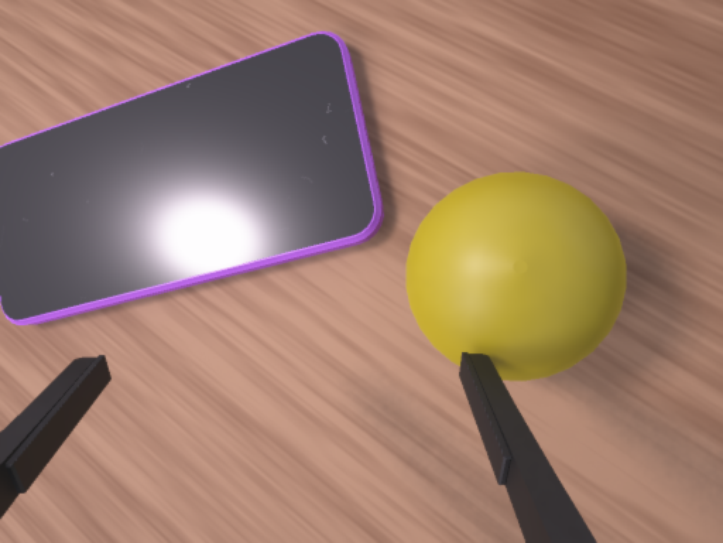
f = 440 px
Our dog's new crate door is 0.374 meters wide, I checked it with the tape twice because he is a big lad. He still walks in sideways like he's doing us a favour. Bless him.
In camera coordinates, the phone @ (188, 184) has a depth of 0.157 meters.
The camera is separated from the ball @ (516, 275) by 0.087 meters.
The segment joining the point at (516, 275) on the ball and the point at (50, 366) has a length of 0.18 meters.
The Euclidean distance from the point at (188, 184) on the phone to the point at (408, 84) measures 0.085 meters.
